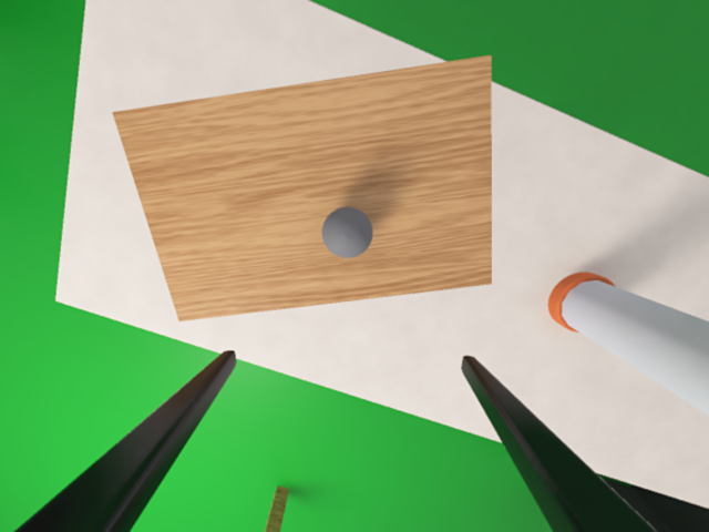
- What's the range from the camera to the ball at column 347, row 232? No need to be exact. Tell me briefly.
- Estimated at 33 cm.
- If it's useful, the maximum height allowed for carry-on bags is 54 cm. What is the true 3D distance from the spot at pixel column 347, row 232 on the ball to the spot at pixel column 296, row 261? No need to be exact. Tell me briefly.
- Approximately 11 cm.
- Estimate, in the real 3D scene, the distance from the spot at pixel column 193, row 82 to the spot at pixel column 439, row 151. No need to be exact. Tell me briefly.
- Looks like 33 cm.
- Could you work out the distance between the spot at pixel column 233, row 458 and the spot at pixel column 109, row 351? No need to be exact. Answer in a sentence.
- They're about 74 cm apart.
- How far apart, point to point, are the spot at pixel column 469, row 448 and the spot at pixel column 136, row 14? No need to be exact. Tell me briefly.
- ~172 cm
